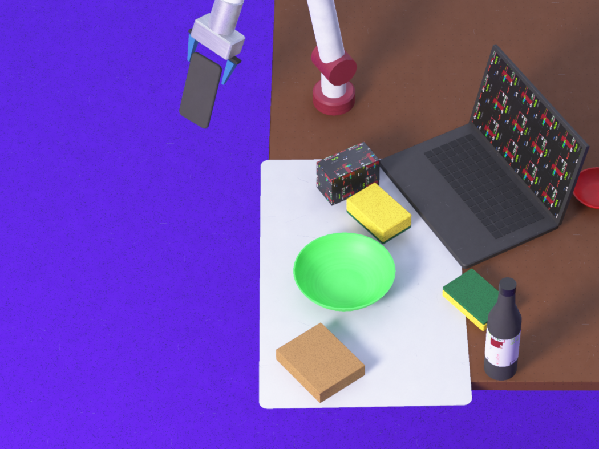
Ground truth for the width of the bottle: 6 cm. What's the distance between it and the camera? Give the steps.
True size = 6.0 cm (as stated)
Endpoints: (487, 327), (520, 330)
Size in the image = sqrt((520 - 487)**2 + (330 - 327)**2) = 33 px
Focal length ~ 2140 px
Distance = focal length * true size / size in the image = 2140 * 6.0 / 33 = 389.1 cm
